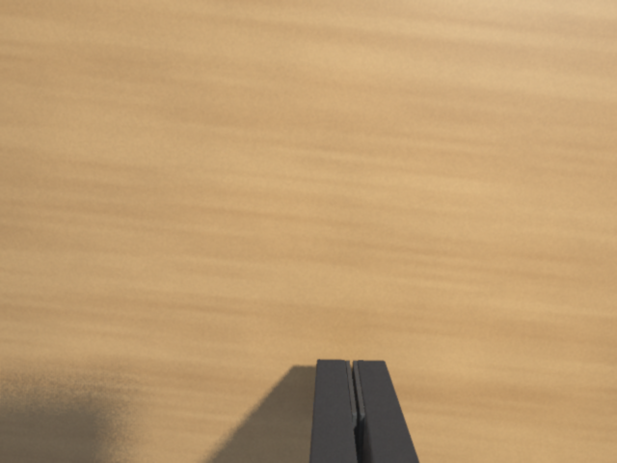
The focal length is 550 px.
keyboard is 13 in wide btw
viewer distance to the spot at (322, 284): 4.9 in
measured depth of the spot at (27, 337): 5.1 in
